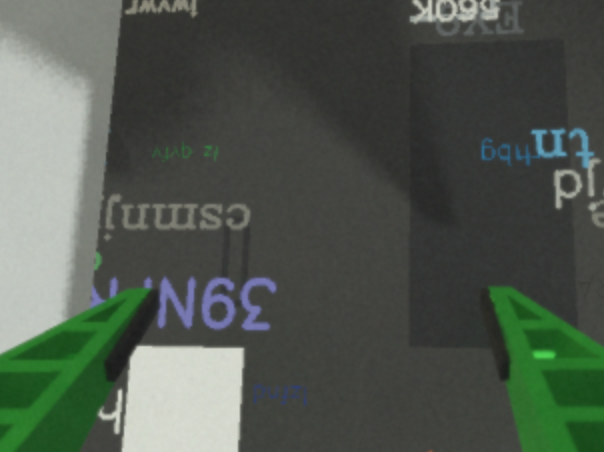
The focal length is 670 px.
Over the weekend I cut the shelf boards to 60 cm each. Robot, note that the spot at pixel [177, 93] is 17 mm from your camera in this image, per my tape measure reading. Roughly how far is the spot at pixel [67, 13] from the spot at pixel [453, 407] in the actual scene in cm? 16 cm.
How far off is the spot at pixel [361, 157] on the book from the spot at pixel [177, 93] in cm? 5 cm.
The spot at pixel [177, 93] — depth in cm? It looks closer to 17 cm, so I'd double-check that 17 mm.
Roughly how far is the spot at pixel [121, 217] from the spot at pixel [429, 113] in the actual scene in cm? 8 cm.
